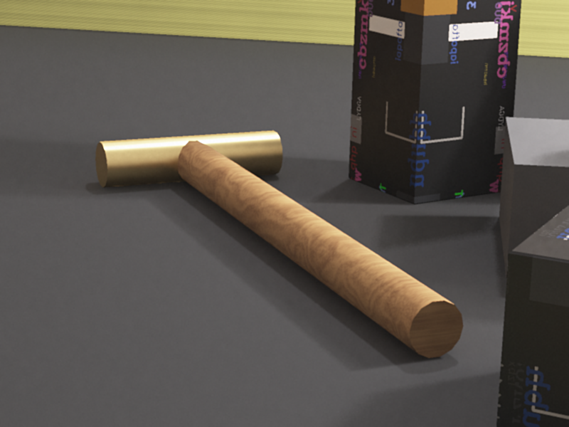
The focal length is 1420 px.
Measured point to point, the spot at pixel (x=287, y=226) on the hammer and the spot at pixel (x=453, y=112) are 17 cm apart.
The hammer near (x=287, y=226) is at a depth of 69 cm.
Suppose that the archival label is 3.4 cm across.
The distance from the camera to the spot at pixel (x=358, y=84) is 85 cm.
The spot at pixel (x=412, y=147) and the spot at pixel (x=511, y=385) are 35 cm apart.
